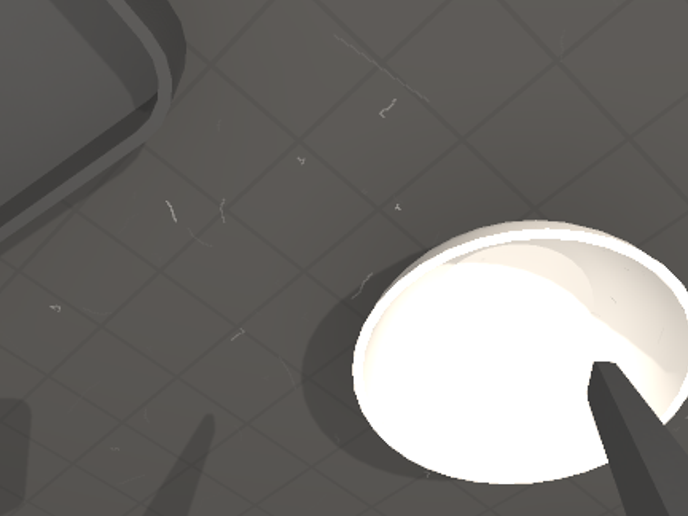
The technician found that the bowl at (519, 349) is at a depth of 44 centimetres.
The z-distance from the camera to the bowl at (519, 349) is 44 centimetres.
